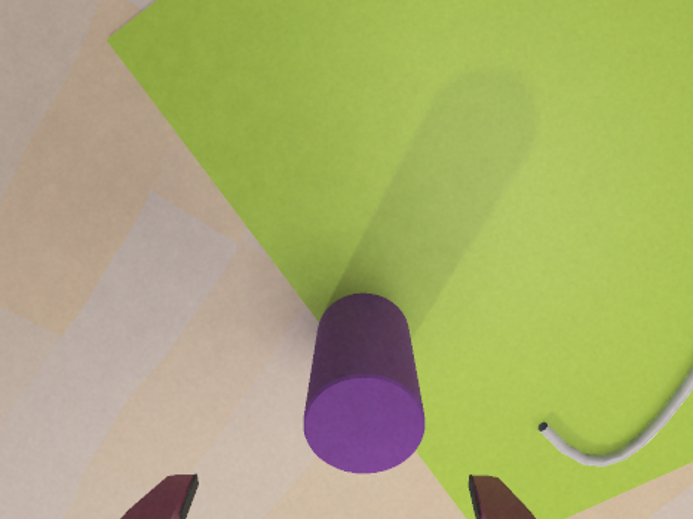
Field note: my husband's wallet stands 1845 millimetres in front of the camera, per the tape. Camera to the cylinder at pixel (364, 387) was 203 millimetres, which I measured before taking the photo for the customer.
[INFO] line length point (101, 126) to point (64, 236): 60 millimetres
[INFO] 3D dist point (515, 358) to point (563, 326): 30 millimetres
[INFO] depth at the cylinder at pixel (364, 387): 203 millimetres
